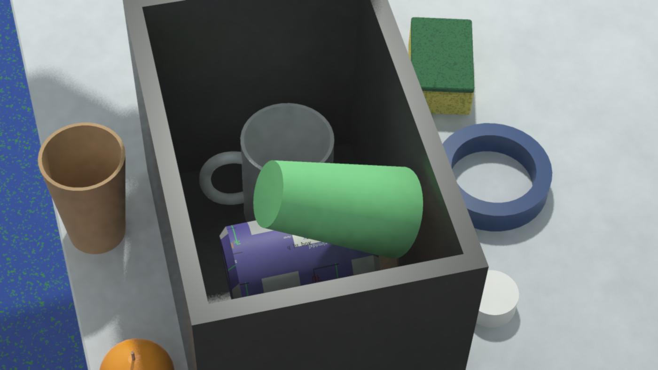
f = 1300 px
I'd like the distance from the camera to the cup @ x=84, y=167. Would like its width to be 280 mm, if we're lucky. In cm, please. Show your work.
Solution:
Real size ~ 6.3 cm
Edge pixels: (48, 188), (125, 188)
Size in pixels = 125 - 48 = 77 px
Depth = focal length * real size / size in pixels = 1300 * 6.3 / 77 = 106.4 cm
